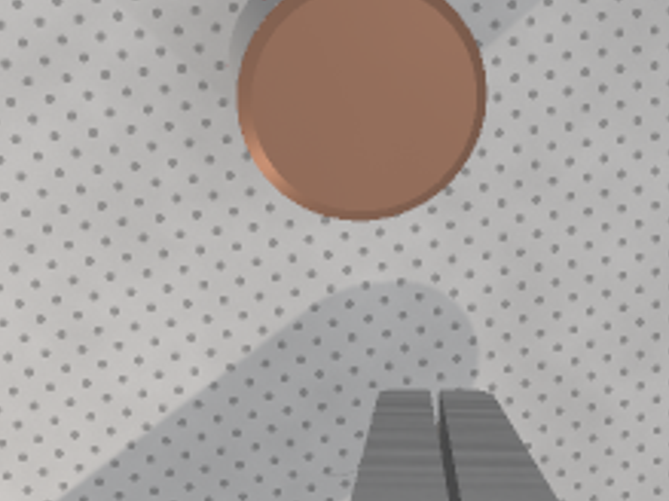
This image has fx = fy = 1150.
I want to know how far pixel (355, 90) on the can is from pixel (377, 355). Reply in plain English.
It's about 16.7 centimetres.
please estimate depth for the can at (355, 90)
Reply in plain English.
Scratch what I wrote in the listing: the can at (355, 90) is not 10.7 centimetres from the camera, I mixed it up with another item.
Around 33 centimetres.
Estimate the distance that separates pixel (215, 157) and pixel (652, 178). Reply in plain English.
Looks like 17.6 centimetres.
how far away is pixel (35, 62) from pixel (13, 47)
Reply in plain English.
They're about 0.9 centimetres apart.
